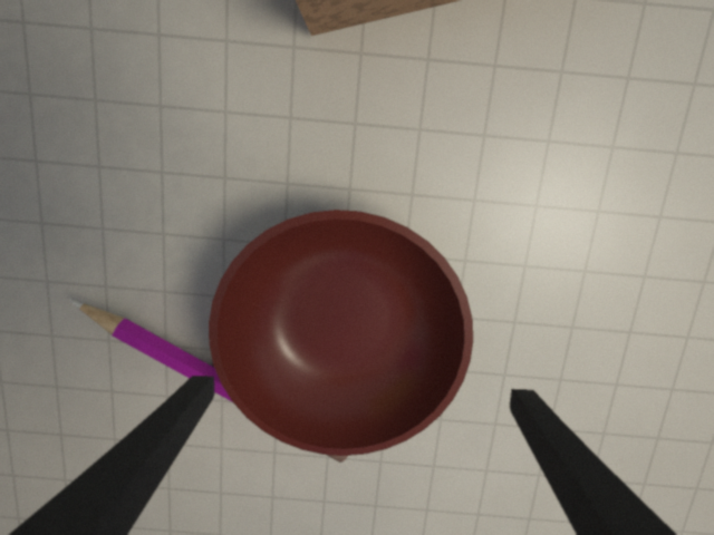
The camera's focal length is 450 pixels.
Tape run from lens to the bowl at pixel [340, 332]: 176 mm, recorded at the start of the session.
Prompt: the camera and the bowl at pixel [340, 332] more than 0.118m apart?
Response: Yes

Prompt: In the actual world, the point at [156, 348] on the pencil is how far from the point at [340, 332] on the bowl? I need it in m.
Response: 0.072

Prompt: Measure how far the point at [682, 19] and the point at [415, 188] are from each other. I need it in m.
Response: 0.105

